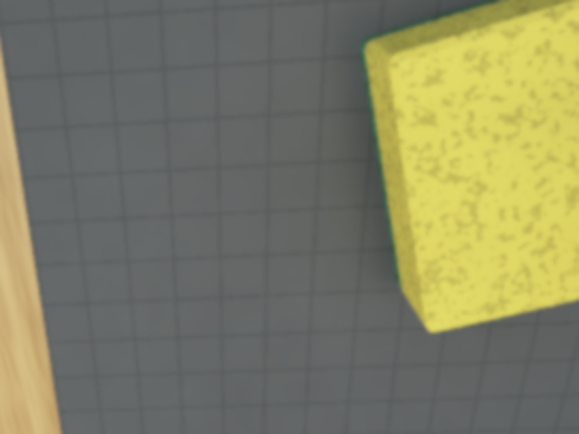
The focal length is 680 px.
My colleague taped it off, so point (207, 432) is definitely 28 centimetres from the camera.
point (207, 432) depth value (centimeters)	28
